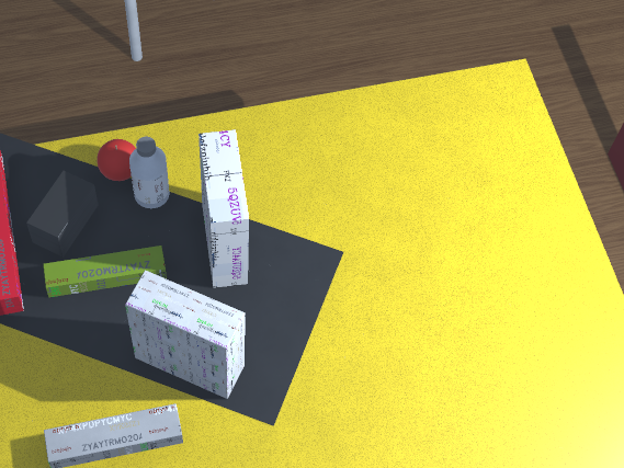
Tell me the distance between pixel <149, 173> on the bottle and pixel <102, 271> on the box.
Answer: 0.17 m
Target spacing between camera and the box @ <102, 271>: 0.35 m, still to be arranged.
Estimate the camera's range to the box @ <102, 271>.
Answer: 1.82 m
